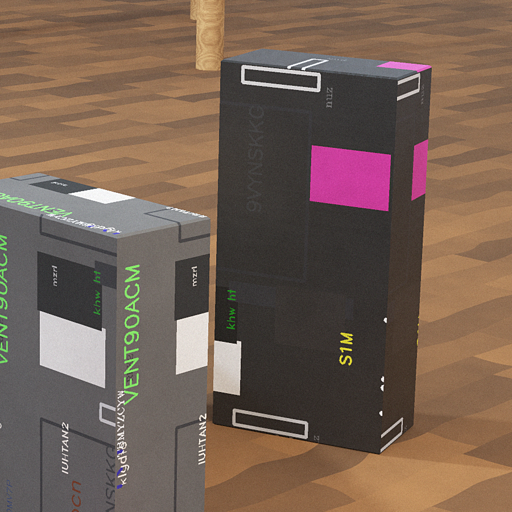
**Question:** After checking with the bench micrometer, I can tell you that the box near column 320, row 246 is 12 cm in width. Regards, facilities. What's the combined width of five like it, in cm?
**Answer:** It works out to 60 cm.

